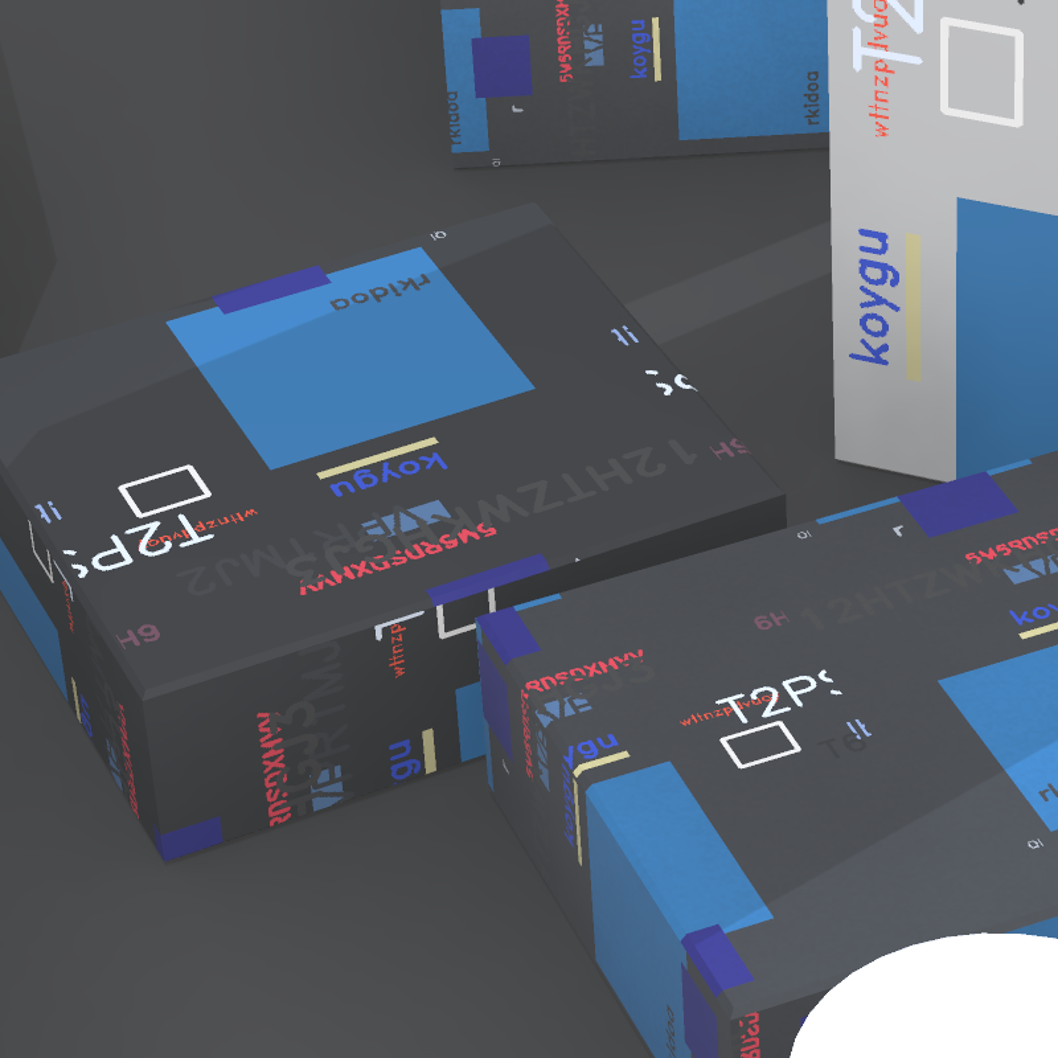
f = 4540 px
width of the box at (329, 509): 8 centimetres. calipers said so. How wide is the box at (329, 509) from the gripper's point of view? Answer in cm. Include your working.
Actual size ≈ 8.0 cm (given)
Answer: 8.0 cm
